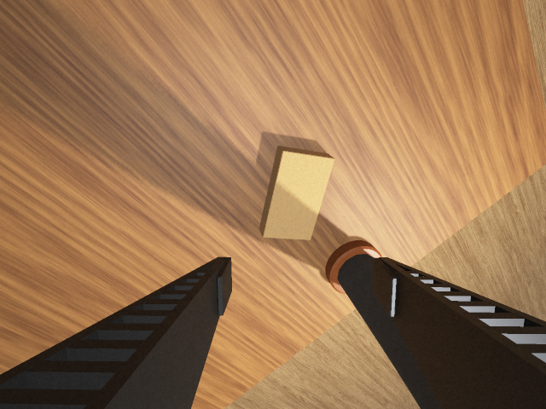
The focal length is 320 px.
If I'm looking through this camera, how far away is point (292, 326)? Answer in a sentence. Measured from the camera, point (292, 326) is 0.532 metres away.
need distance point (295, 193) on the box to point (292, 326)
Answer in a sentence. Taking depth into account, point (295, 193) on the box and point (292, 326) are 0.257 metres apart.
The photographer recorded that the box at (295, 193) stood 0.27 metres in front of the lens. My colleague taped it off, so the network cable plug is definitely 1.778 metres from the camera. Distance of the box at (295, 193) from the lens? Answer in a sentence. The box at (295, 193) sits 0.27 metres from the camera.
